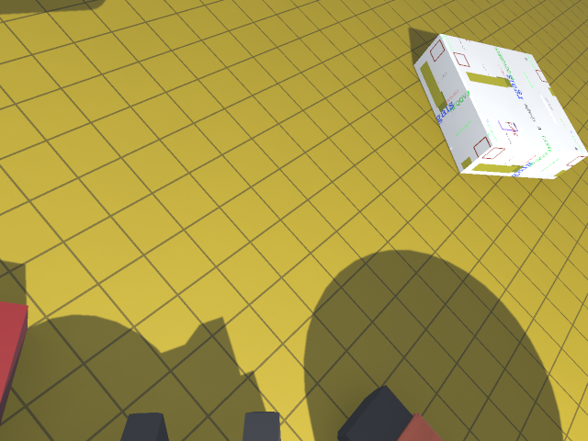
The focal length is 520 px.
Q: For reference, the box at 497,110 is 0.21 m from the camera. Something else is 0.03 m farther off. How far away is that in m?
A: 0.24 m
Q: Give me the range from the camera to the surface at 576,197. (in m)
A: 0.241 m
